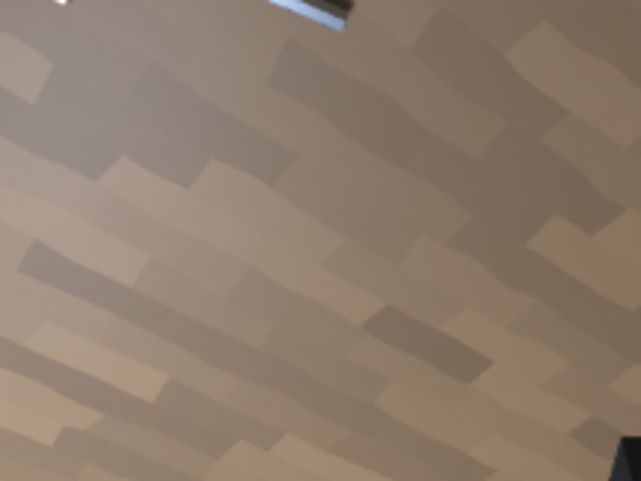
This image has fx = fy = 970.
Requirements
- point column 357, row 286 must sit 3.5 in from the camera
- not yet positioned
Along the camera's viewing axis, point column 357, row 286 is 14.3 in out.
